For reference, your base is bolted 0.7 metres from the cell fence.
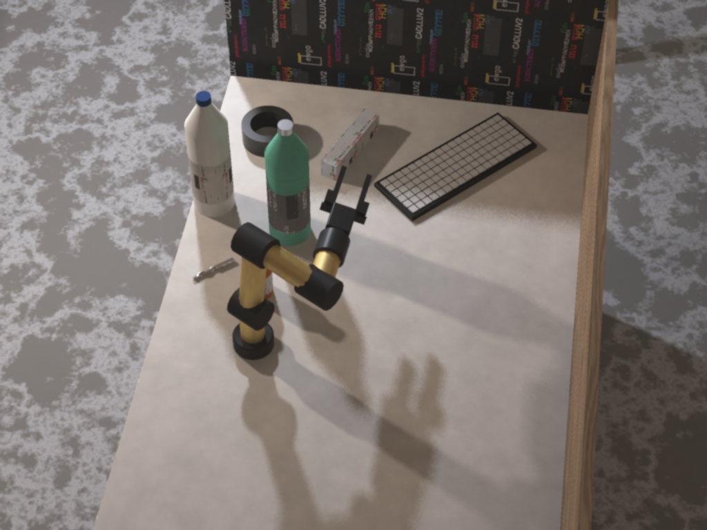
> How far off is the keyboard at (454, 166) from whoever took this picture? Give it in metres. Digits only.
3.1
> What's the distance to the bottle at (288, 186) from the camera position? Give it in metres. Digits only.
2.8
